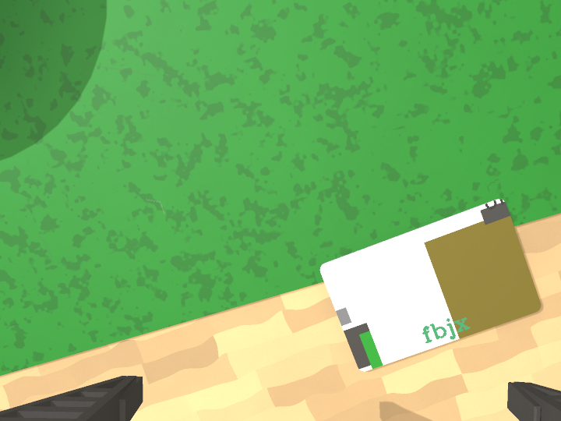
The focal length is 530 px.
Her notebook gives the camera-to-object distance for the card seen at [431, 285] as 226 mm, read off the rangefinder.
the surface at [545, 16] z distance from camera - 210 mm
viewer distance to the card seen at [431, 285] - 226 mm
